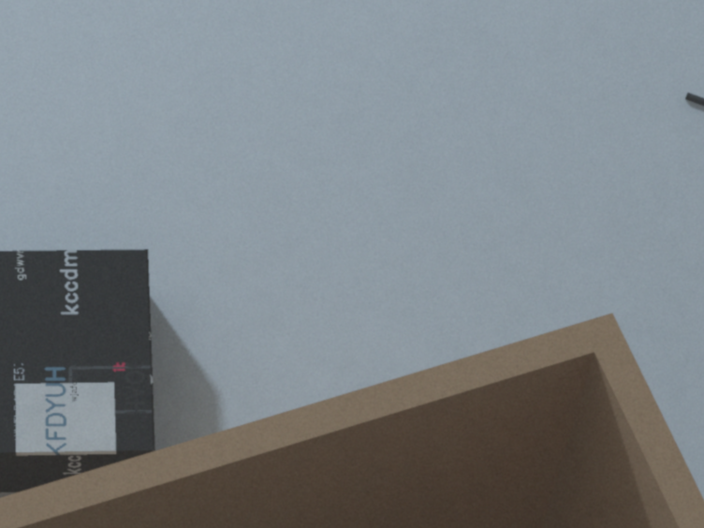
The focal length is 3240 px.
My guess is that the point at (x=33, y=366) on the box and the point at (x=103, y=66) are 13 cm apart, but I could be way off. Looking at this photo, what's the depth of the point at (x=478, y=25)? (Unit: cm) 124.8
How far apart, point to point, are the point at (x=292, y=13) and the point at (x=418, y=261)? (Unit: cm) 11.9
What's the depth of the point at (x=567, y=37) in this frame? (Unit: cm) 124.8
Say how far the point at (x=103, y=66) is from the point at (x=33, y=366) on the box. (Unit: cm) 15.2
